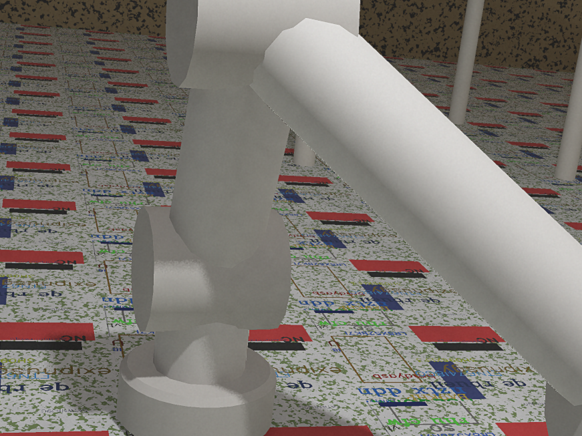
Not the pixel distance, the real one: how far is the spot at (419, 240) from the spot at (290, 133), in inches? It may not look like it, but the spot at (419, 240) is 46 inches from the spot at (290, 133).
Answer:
46 inches
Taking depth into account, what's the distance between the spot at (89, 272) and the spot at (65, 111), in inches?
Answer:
30 inches
